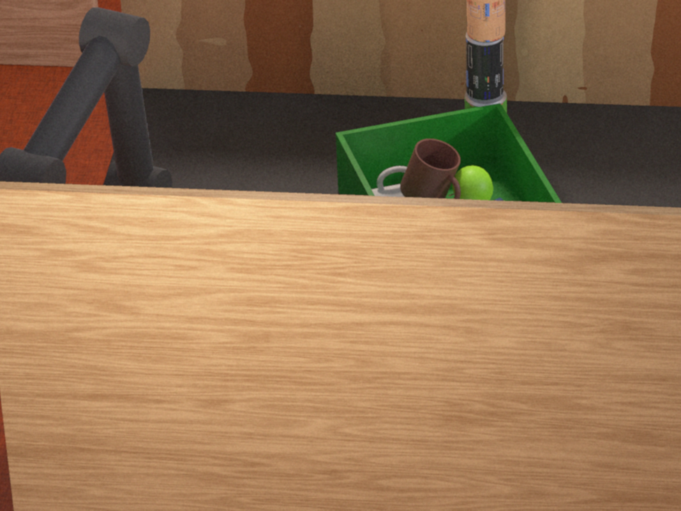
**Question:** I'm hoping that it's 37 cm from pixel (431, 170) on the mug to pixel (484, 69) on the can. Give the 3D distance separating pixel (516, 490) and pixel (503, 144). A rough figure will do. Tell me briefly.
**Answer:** approx 87 cm

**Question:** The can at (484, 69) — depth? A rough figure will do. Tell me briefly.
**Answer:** About 562 cm from the camera.

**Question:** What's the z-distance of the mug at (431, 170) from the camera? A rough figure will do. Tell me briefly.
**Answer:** Roughly 539 cm.

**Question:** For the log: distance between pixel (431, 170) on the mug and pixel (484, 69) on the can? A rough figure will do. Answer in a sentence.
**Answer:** My estimate is 30 cm.

